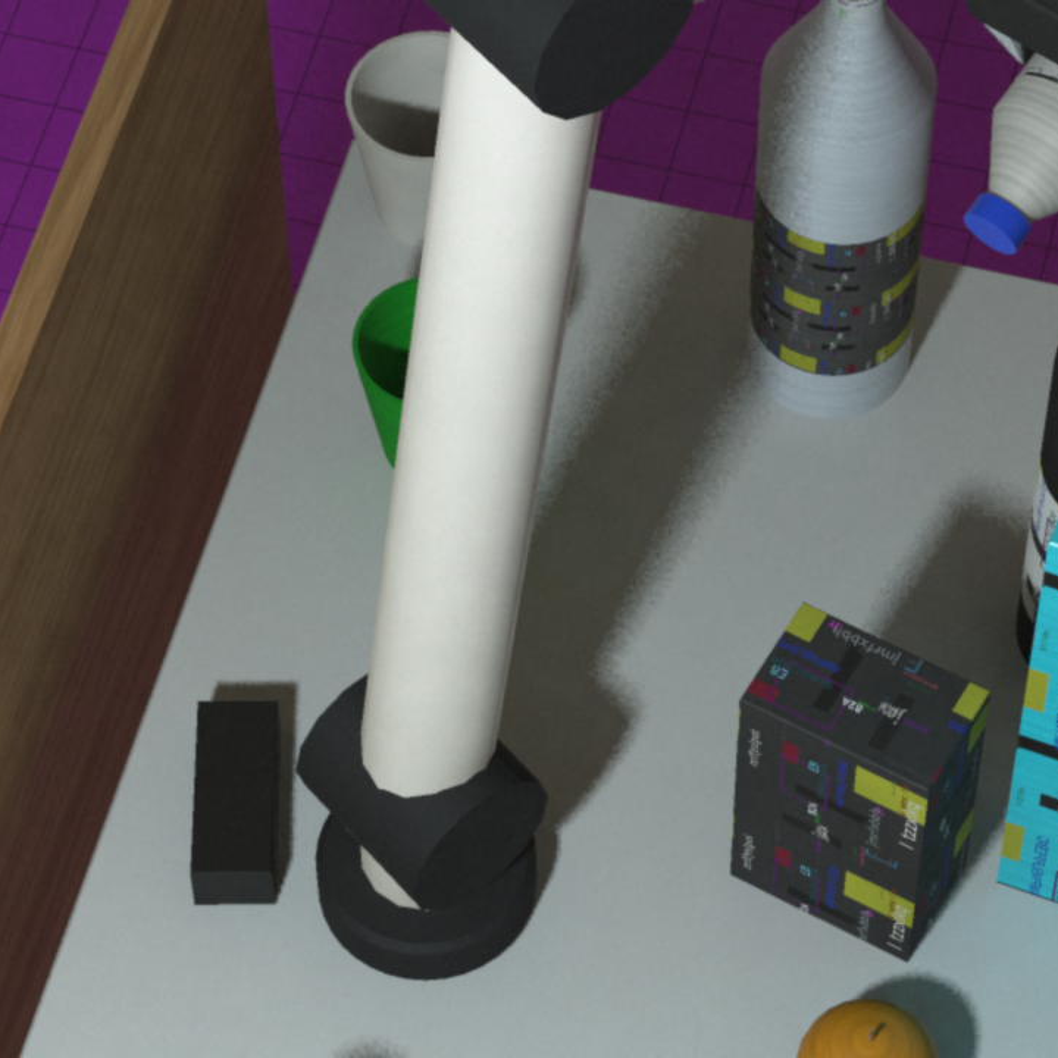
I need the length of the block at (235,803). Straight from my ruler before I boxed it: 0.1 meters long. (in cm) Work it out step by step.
Real span ≈ 10.0 cm (from the question)
Answer: 10.0 cm
